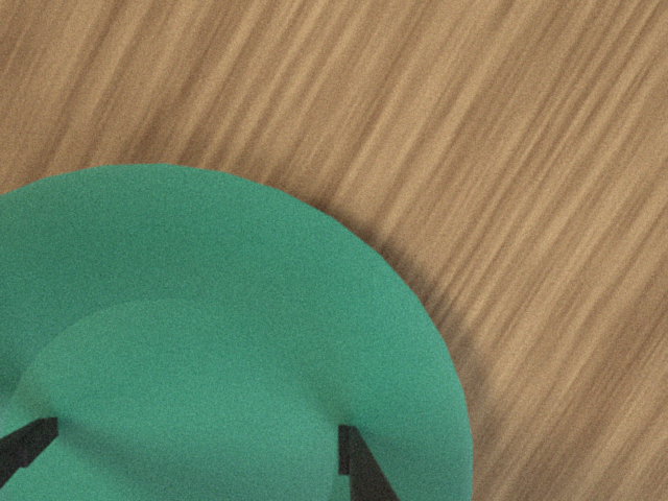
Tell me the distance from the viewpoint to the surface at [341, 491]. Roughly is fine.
0.16 meters.
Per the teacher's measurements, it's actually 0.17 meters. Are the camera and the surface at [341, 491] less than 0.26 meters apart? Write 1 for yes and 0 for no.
1
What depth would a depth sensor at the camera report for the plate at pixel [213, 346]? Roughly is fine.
0.16 meters.
